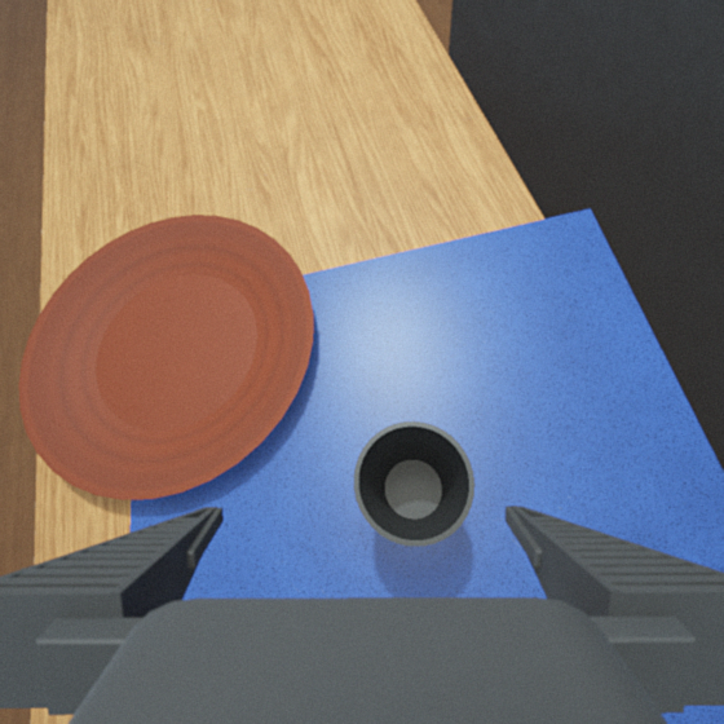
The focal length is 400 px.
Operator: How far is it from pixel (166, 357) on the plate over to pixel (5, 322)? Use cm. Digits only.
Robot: 139.7
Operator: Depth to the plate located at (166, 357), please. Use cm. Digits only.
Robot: 37
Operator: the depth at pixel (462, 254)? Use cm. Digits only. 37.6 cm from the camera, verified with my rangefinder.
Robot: 37.6
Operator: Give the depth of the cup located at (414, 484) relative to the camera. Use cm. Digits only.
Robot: 30.5
